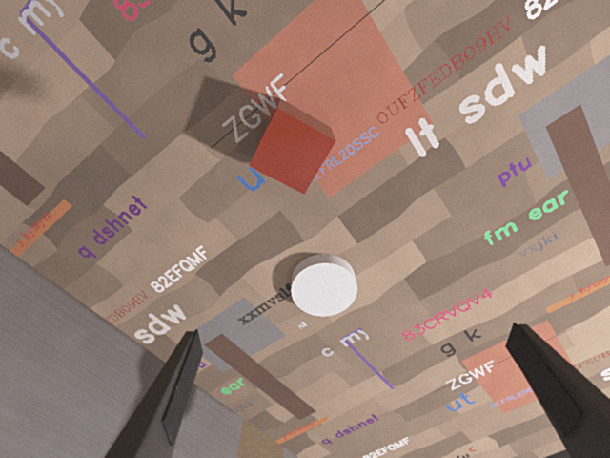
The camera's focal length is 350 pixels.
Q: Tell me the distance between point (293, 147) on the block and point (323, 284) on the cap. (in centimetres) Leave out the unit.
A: 11
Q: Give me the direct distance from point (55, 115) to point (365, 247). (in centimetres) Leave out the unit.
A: 21.3
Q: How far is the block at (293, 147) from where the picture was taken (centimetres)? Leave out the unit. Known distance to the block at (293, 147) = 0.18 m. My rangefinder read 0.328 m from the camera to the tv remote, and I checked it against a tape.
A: 18
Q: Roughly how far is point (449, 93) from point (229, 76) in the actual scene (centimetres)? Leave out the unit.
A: 12.7
